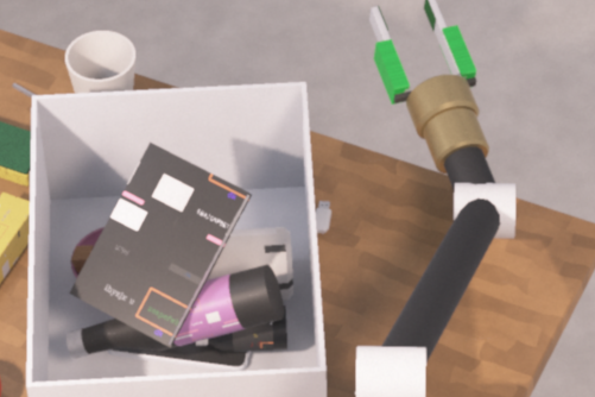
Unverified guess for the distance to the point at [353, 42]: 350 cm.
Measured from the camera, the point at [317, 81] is 431 cm away.
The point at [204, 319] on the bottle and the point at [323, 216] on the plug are 27 cm apart.
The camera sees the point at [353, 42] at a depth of 436 cm.
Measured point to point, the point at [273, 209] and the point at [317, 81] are 116 cm apart.
